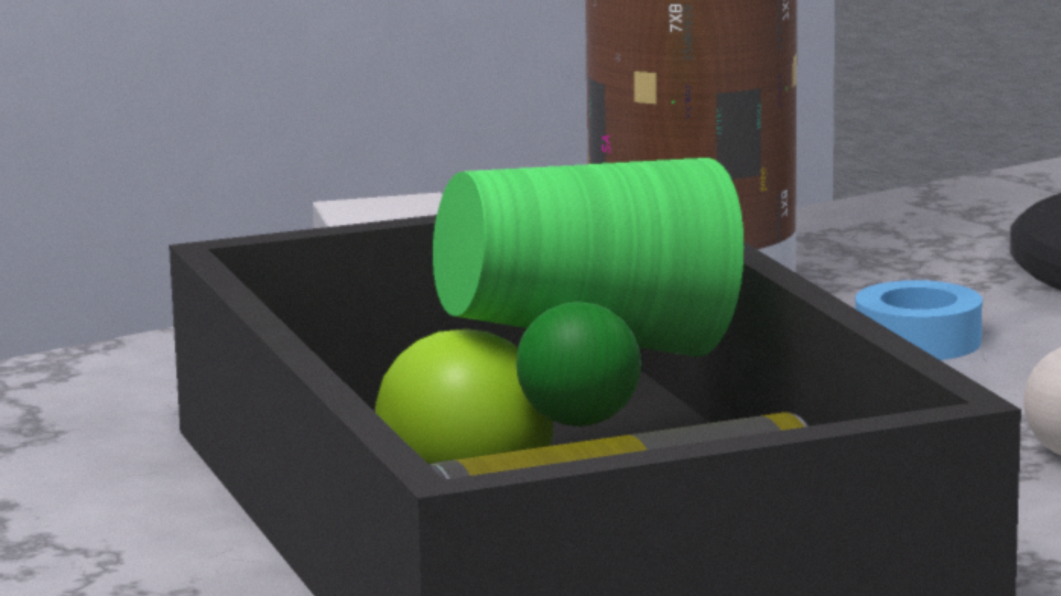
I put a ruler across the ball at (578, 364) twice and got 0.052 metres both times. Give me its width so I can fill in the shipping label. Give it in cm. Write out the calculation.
Actual size = 5.2 cm (given)
So the width is 5.2 cm.
